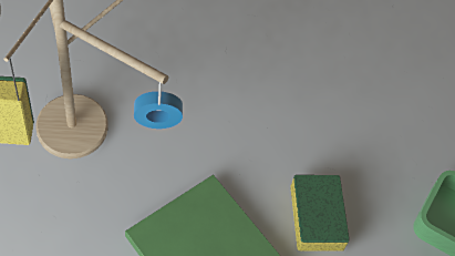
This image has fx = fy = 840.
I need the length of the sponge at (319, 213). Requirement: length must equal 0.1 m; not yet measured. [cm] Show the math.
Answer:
Distance ≈ 124.2 cm
Edge pixels: (315, 175), (323, 249)
Span in pixels = sqrt((323 - 315)^2 + (249 - 175)^2) = 74 px
Real span = distance * span in pixels / focal length = 124.2 * 74 / 840 = 10.9 cm
